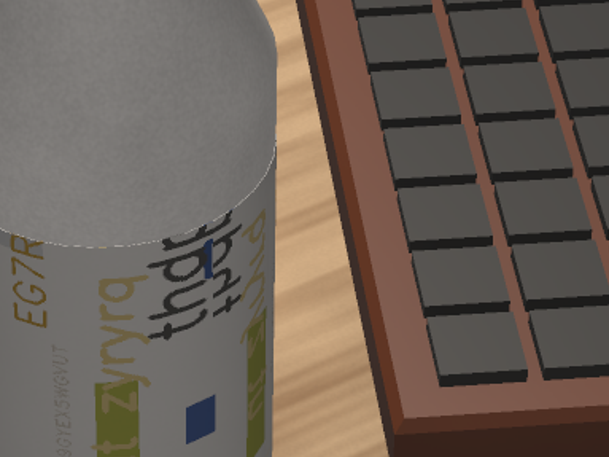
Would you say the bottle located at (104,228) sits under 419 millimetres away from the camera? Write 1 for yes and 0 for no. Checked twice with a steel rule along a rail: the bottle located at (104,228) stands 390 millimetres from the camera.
1.

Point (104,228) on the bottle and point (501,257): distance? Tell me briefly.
122 millimetres

